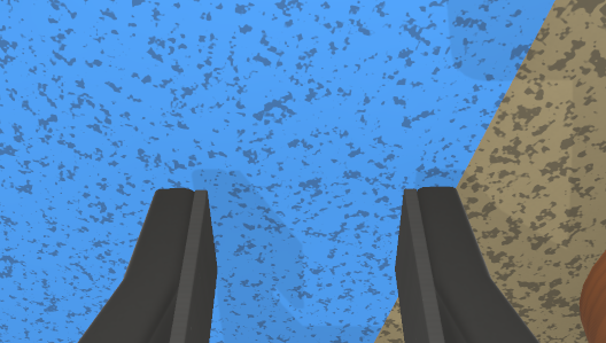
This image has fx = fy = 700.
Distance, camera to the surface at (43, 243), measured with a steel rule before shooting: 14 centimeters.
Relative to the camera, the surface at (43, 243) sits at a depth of 14 centimeters.
